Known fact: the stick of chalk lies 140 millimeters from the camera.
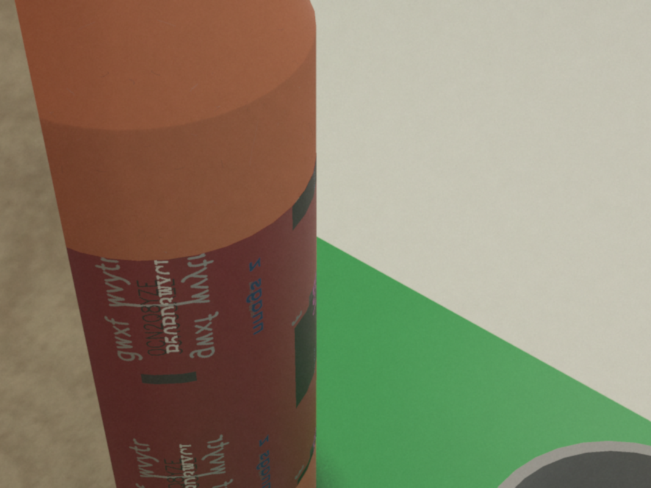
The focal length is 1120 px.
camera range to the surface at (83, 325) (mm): 263
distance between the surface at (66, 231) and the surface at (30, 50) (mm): 43
